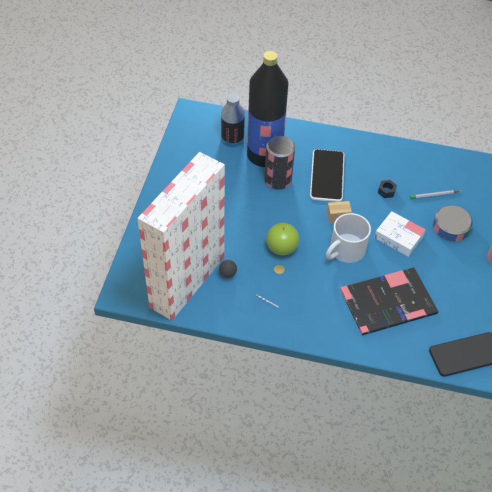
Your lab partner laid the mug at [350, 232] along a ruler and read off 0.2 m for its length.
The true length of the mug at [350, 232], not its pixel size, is 0.2 m.
